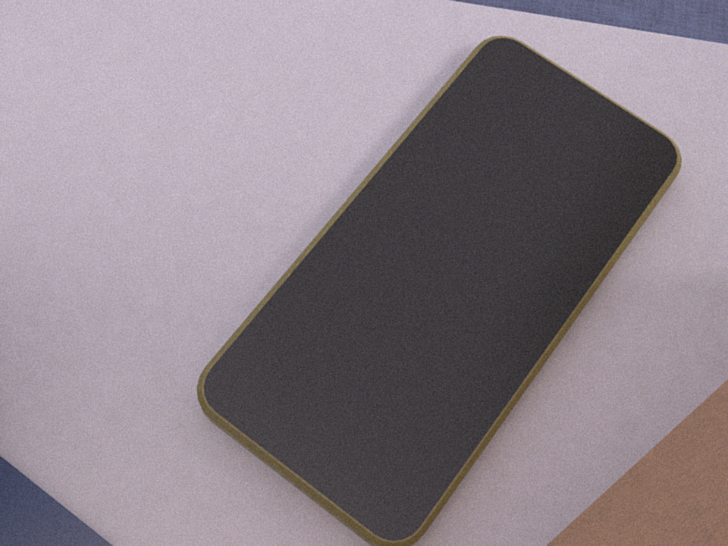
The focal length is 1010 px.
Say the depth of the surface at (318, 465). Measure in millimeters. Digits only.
264
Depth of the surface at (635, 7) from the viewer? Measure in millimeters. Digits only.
1475
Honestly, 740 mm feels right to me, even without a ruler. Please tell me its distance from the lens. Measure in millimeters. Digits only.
1475
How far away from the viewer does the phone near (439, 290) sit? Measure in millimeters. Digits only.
284
